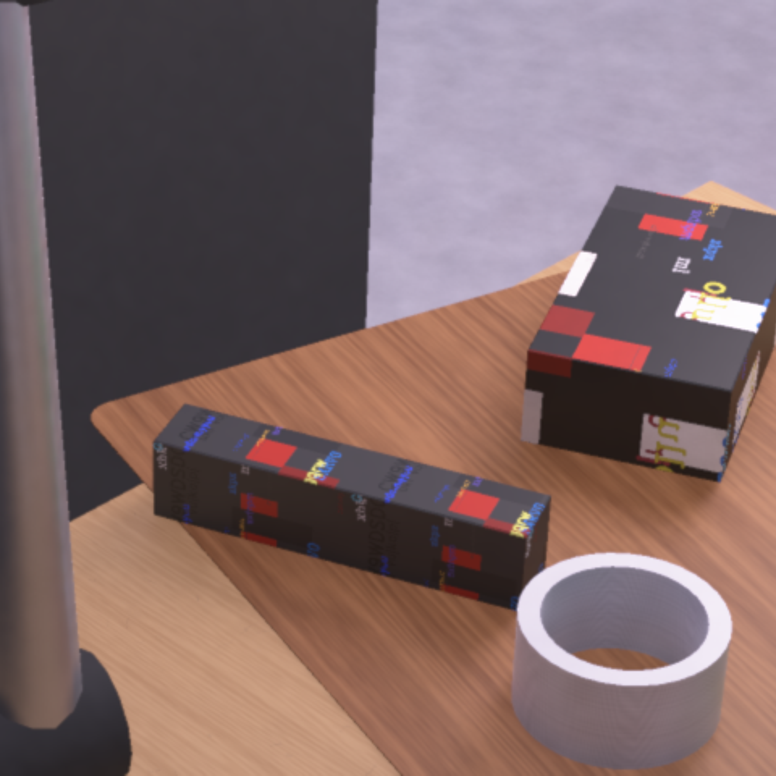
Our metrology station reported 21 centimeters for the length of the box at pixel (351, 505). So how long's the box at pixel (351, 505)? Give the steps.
Actual size = 21.0 cm (your figure)
No estimate is needed, so the answer is 21.0 cm.
